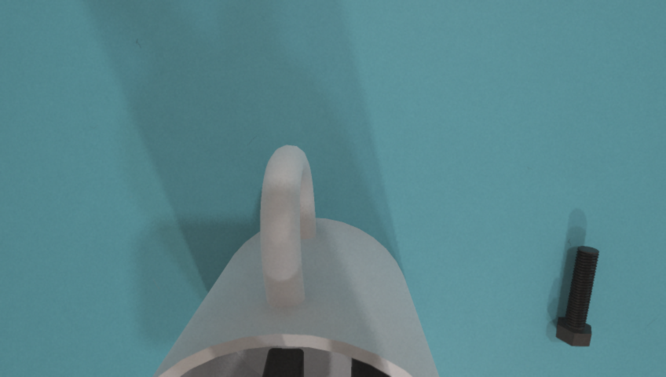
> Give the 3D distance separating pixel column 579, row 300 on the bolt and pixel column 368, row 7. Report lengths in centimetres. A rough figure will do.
About 15 centimetres.
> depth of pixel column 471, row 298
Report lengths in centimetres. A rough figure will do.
About 17 centimetres.
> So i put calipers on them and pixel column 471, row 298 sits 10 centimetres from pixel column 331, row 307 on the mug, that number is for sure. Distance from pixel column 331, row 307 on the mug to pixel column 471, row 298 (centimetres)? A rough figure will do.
10 centimetres.
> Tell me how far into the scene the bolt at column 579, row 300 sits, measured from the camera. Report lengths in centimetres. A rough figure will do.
About 16 centimetres.
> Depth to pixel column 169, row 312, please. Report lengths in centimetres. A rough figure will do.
About 18 centimetres.
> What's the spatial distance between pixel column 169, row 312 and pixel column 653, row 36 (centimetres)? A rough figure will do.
About 23 centimetres.
